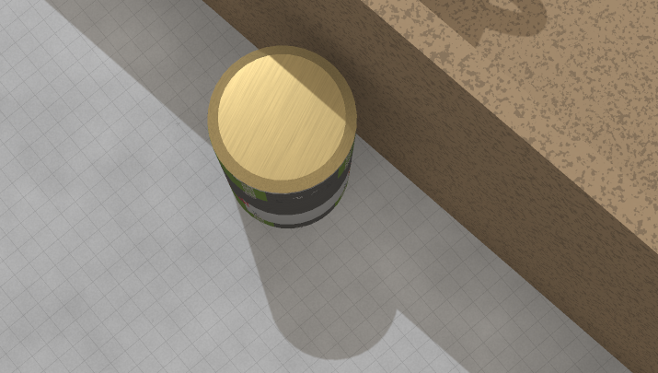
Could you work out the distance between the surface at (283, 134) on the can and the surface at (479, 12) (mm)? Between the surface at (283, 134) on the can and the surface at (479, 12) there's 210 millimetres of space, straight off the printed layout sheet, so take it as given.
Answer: 210 millimetres
